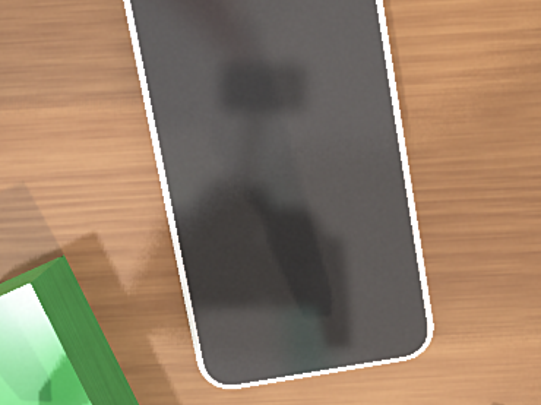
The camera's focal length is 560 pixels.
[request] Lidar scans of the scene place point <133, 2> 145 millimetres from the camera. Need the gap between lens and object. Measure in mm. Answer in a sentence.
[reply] The camera is 145 millimetres from point <133, 2>.
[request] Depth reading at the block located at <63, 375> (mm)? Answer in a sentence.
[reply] It's 148 millimetres away.
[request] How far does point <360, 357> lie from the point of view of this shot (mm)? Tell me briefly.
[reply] 166 millimetres.
